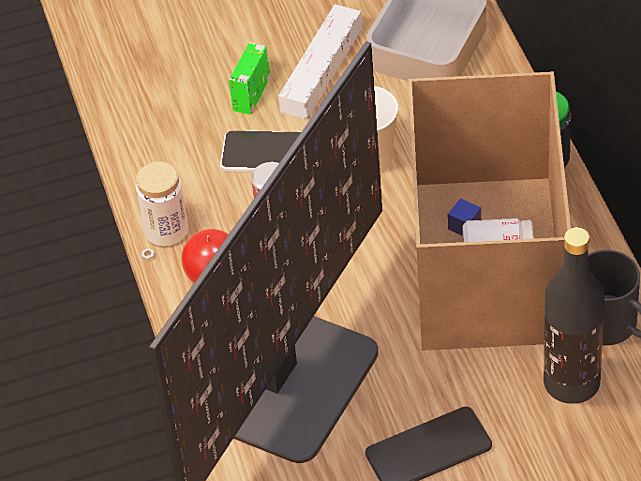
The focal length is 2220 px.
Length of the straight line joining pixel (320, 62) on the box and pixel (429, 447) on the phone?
0.7 metres
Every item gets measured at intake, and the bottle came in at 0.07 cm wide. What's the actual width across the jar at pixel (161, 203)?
0.06 metres
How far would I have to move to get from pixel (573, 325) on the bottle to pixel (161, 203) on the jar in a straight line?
0.63 metres
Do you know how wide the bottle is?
0.07 cm can't be right. It looks like about 0.07 metres.
